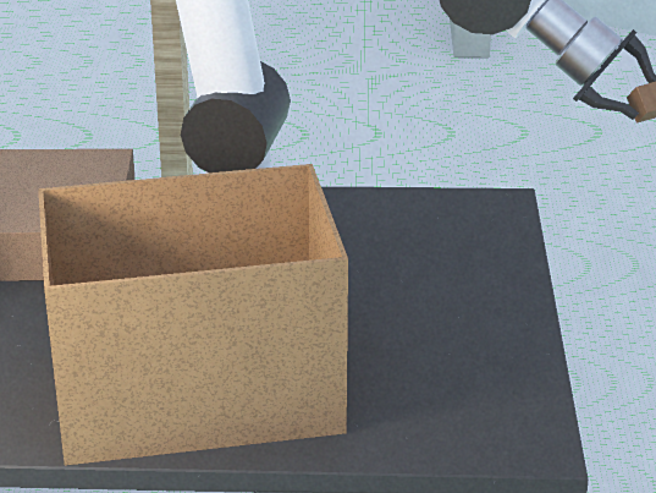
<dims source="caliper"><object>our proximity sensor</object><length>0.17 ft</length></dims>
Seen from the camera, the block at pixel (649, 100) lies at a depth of 5.7 ft.
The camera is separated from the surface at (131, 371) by 5.1 ft.
